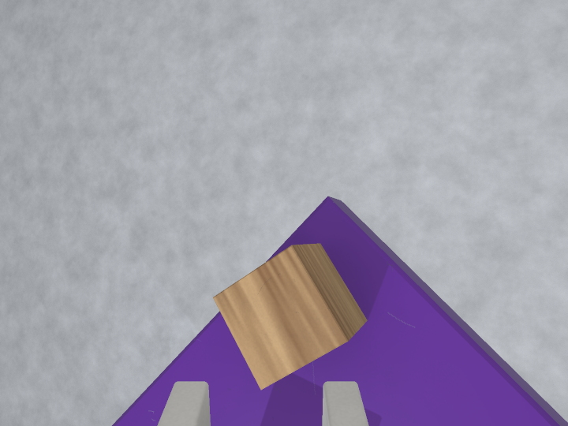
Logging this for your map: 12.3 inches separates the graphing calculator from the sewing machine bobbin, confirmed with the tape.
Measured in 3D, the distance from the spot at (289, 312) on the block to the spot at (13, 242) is 53 inches.
